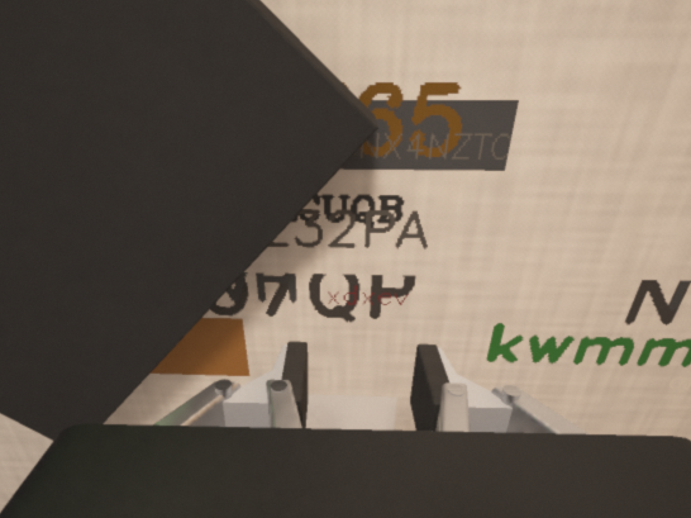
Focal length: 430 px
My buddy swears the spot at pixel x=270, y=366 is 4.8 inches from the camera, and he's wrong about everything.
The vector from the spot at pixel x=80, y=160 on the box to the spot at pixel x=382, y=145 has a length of 4.2 inches.
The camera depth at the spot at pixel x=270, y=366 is 8.6 inches.
